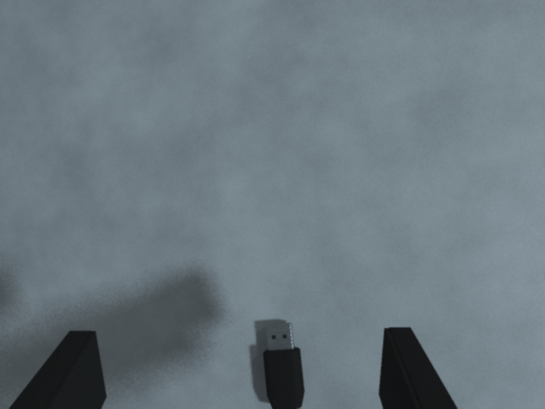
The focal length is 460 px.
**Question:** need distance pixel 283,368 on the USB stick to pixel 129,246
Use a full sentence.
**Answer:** Taking depth into account, pixel 283,368 on the USB stick and pixel 129,246 are 4.1 inches apart.

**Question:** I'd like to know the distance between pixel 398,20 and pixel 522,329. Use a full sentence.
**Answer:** A string stretched from pixel 398,20 to pixel 522,329 would measure 6.2 inches.

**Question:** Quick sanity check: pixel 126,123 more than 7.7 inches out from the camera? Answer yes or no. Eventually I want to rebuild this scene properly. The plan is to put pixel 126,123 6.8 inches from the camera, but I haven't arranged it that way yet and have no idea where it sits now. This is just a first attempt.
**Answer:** Yes.

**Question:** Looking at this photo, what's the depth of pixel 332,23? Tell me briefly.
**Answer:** The distance between the lens and pixel 332,23 is 9.5 inches.

